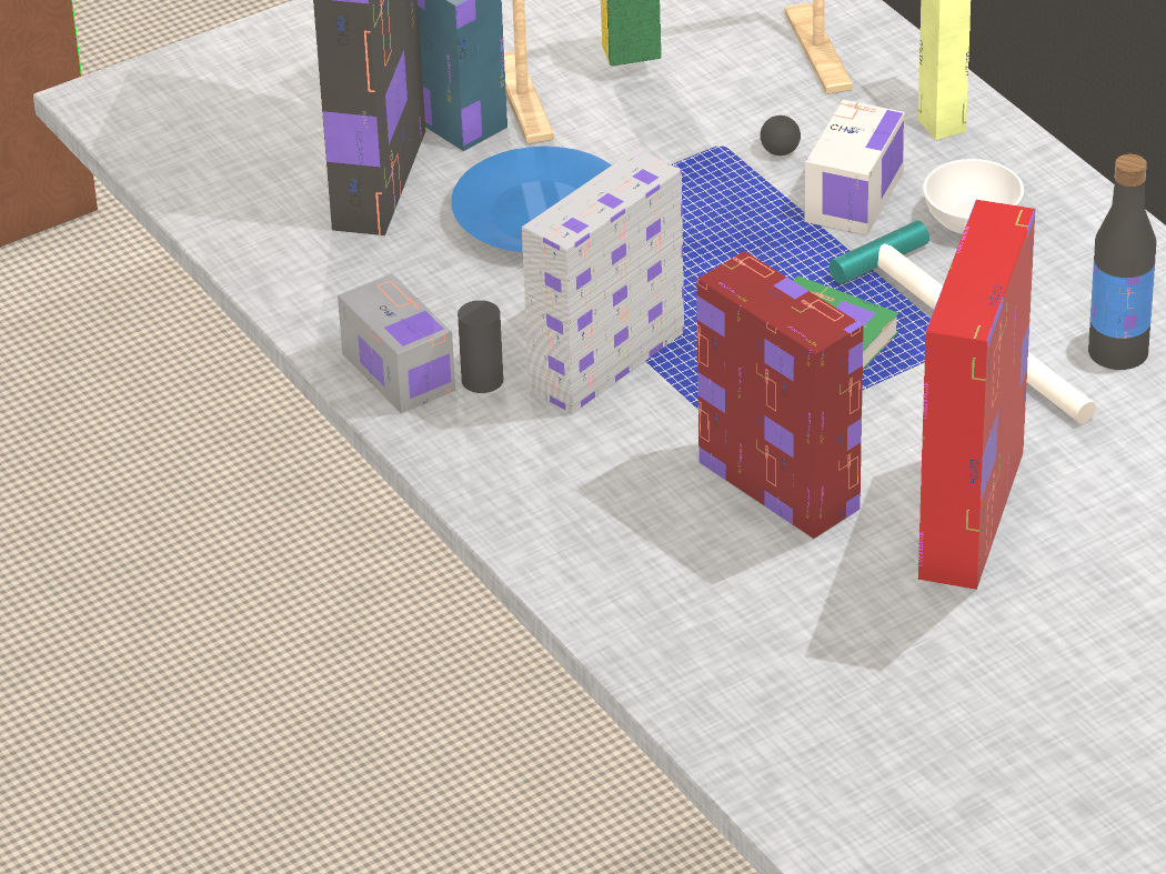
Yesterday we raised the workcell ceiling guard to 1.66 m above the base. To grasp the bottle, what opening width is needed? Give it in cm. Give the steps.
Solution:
Distance from the camera ≈ 415.6 cm
Opposite edges: (1094, 260), (1154, 264)
Size in pixels = √((1154 − 1094)² + (264 − 260)²) = 60 px
Focal length ≈ 4270 px
Physical size = distance from the camera × size in pixels / focal length = 415.6 × 60 / 4270 = 5.8 cm
